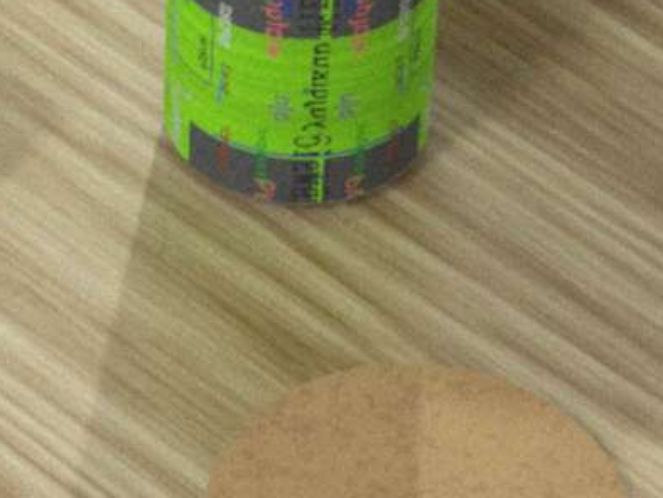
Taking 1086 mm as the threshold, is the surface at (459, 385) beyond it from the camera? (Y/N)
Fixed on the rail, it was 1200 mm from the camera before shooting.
Y
